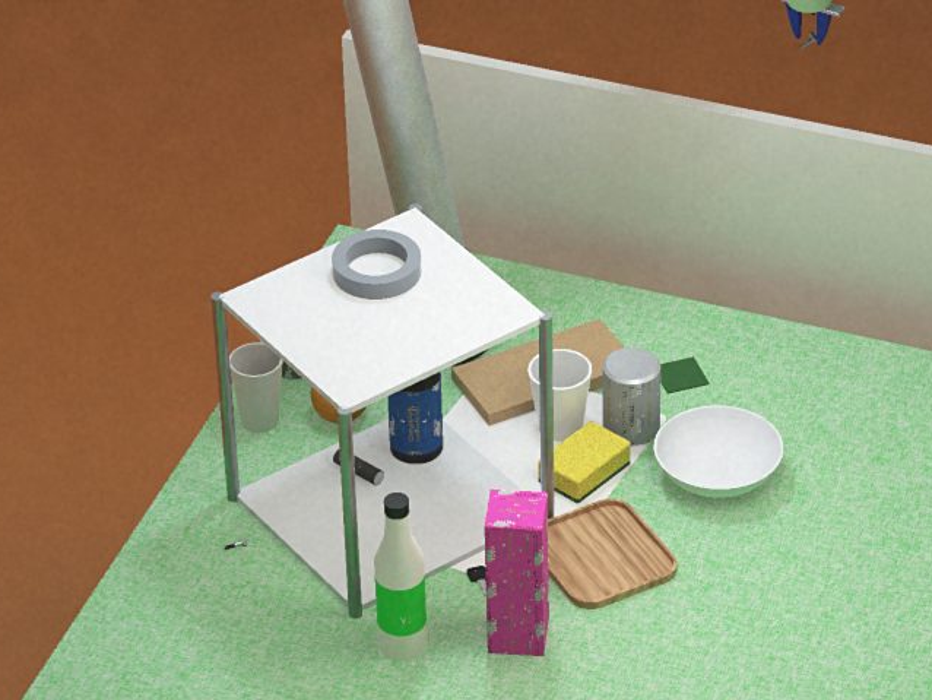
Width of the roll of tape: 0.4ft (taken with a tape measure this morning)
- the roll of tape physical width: 0.4ft.
